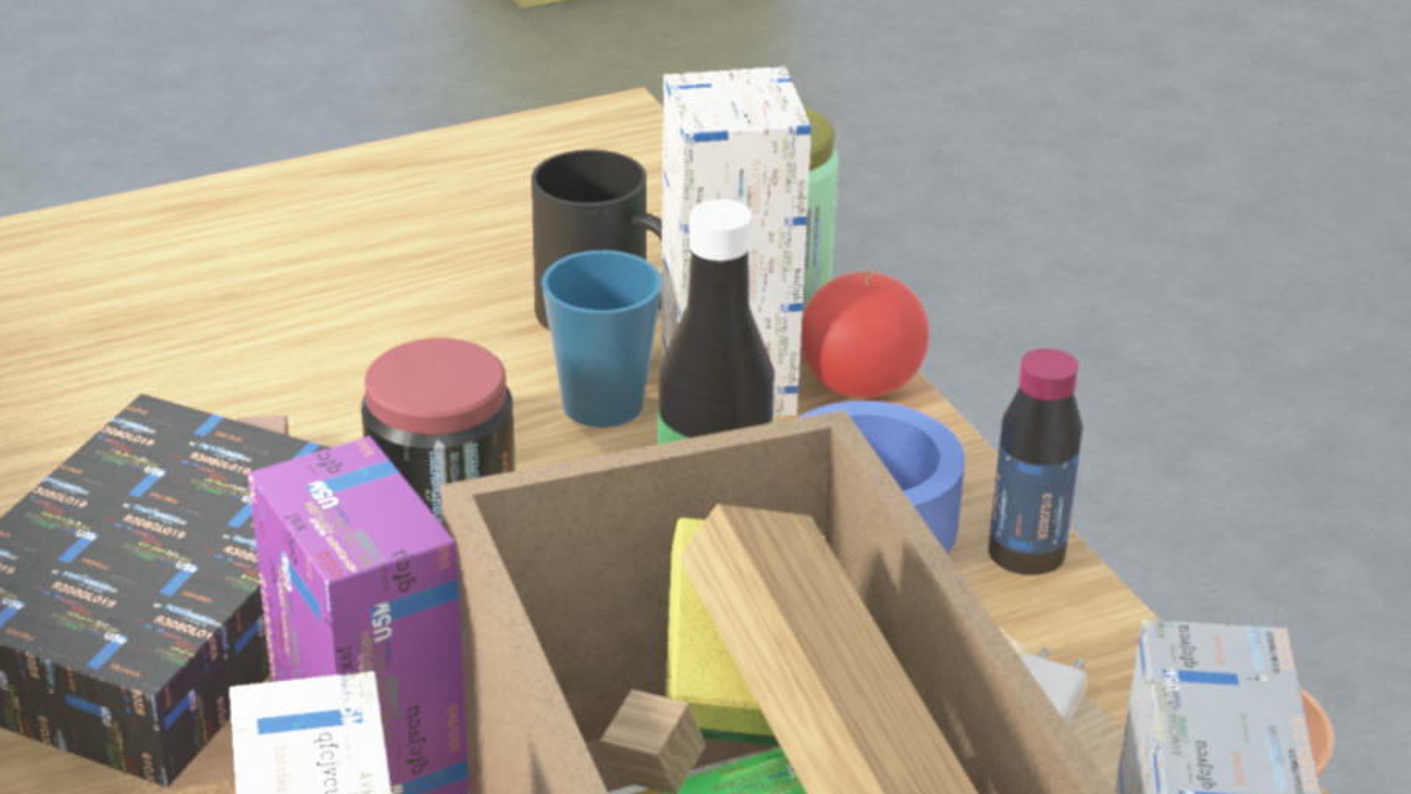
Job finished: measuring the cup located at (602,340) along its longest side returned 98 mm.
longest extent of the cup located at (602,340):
98 mm
